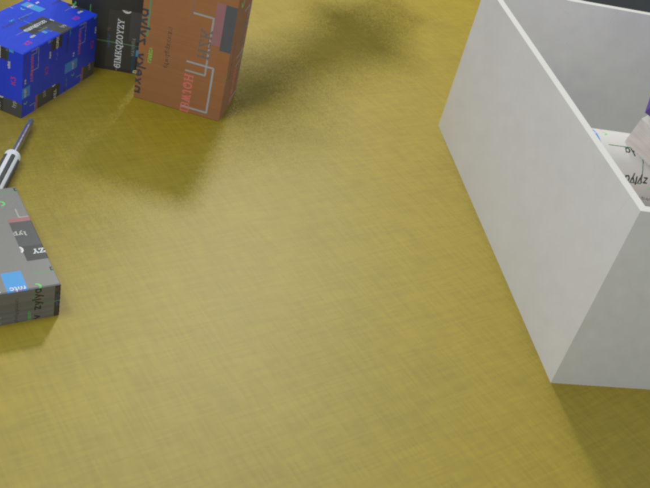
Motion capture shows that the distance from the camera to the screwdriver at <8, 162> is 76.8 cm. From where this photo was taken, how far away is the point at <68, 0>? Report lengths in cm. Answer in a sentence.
Seen from the camera, the point at <68, 0> lies at a depth of 107.6 cm.
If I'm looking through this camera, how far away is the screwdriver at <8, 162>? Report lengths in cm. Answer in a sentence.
The distance between the lens and the screwdriver at <8, 162> is 76.8 cm.
